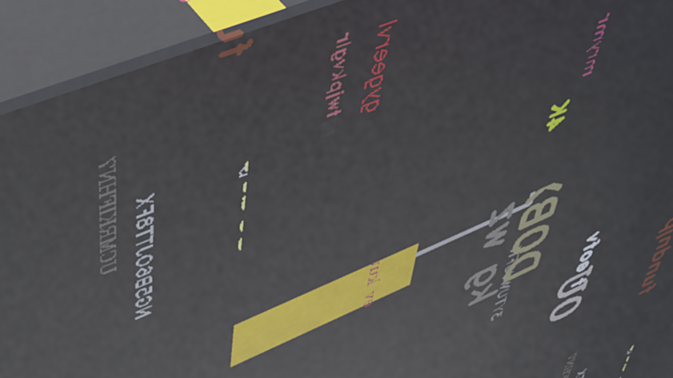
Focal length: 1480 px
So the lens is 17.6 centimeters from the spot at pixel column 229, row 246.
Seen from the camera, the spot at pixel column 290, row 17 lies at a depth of 15.5 centimeters.
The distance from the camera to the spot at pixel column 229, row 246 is 17.6 centimeters.
